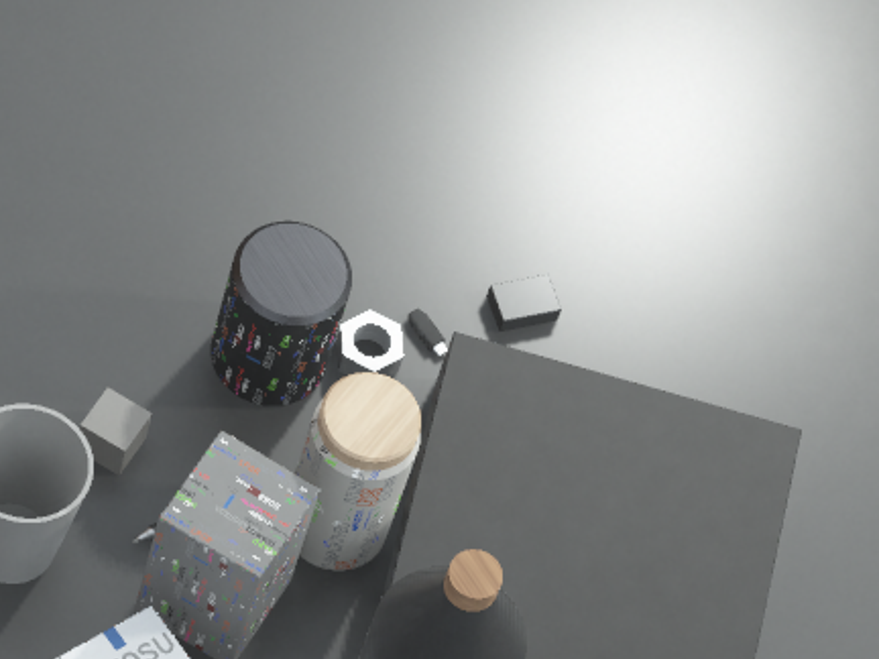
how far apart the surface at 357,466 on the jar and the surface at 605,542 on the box Just about 0.6 ft.
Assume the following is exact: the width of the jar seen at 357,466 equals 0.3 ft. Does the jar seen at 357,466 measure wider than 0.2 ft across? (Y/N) Y
